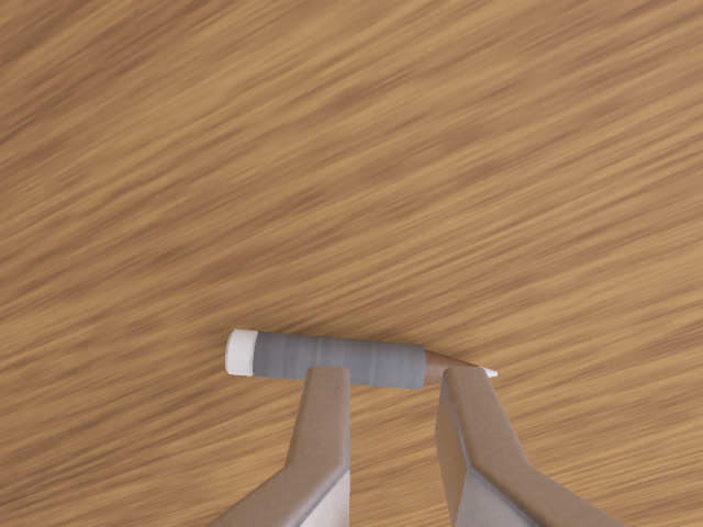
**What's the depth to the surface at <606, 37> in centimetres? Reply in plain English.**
The surface at <606, 37> sits about 10.9 cm away.

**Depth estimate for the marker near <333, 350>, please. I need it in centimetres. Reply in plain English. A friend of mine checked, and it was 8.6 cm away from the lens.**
It's 8.6 cm away.

